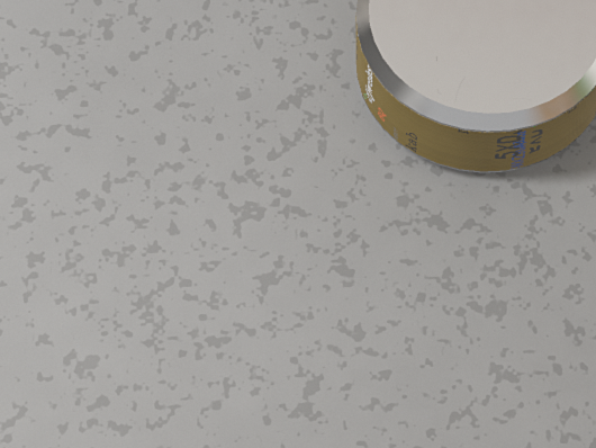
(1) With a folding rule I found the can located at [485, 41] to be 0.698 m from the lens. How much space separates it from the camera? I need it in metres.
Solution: That's 0.698 m.
